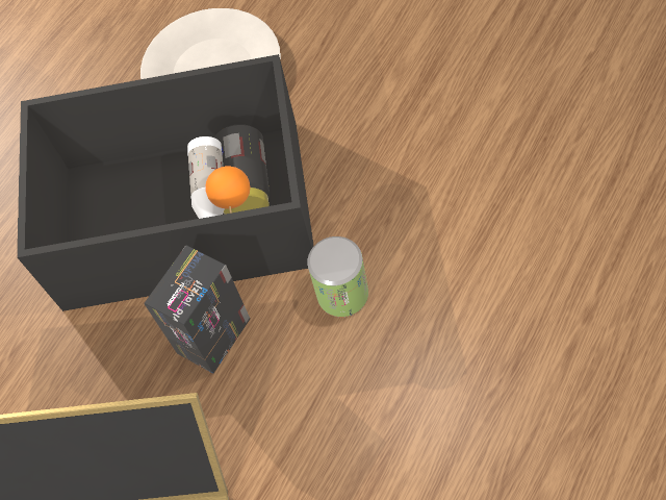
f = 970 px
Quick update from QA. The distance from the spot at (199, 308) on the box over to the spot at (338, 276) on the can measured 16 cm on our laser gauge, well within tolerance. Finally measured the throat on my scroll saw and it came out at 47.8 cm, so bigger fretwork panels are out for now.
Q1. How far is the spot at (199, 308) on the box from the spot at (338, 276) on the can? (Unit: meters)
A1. 0.16 m.

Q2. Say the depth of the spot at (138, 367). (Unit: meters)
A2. Roughly 1.166 m.

